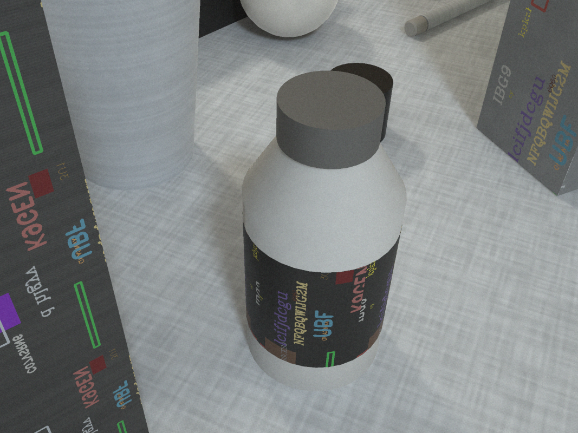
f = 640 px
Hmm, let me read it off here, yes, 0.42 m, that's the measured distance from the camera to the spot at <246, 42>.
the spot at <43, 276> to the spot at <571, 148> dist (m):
0.243
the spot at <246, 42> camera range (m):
0.42
